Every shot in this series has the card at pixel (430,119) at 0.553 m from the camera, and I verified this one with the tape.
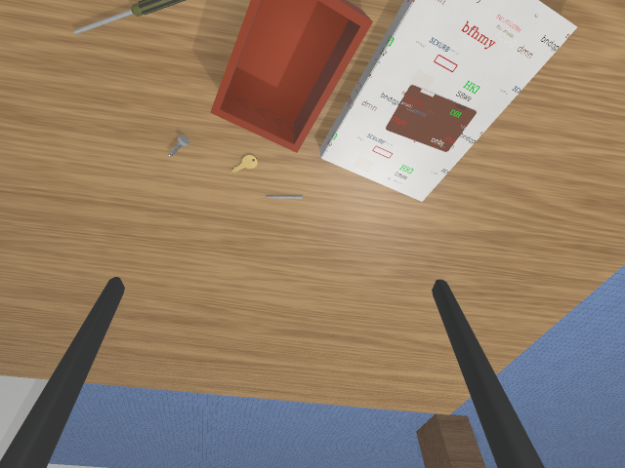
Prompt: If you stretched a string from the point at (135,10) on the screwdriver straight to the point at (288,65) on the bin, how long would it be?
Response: 0.22 m

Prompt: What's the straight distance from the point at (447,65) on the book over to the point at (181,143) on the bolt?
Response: Straight line: 0.427 m.

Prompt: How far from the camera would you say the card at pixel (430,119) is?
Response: No need to estimate: it's 0.553 m.

